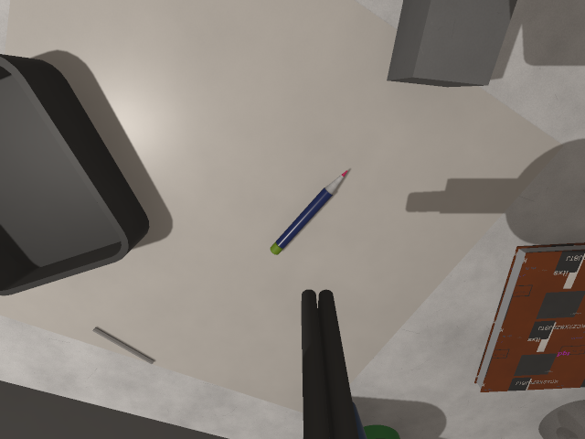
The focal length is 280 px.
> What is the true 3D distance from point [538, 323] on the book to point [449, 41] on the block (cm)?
Roughly 27.1 centimeters
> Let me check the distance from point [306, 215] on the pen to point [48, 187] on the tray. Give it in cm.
Roughly 19.6 centimeters
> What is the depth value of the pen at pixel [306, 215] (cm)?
Roughly 21.9 centimeters
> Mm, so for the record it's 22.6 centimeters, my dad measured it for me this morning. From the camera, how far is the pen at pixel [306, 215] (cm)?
22.6 centimeters
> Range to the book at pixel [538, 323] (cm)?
Roughly 27.4 centimeters
